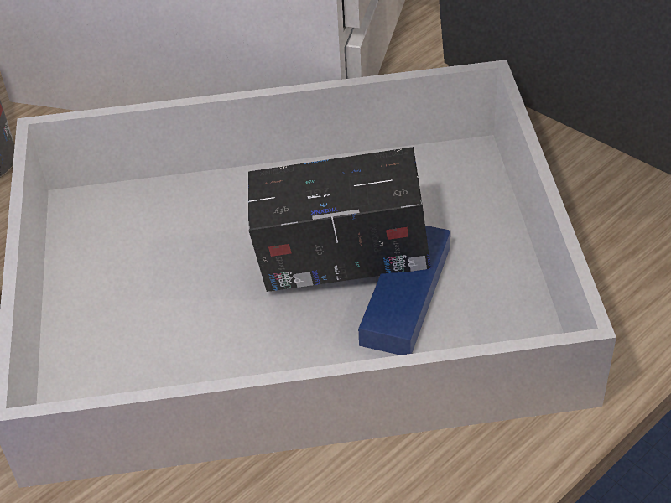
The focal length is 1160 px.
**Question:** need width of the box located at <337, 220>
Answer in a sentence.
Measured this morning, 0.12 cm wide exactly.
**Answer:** About 0.124 meters, going by the photo. Is 0.12 cm a typo?

